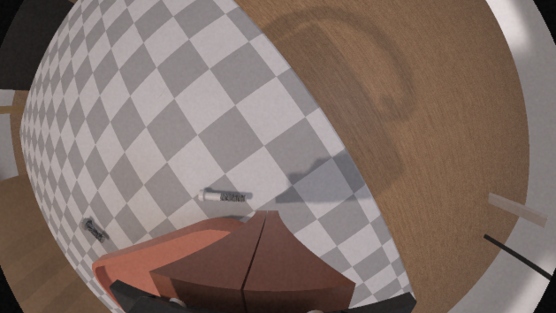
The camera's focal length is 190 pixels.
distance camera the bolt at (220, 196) 13.4 cm
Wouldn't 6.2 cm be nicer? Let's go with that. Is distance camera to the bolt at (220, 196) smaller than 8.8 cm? No
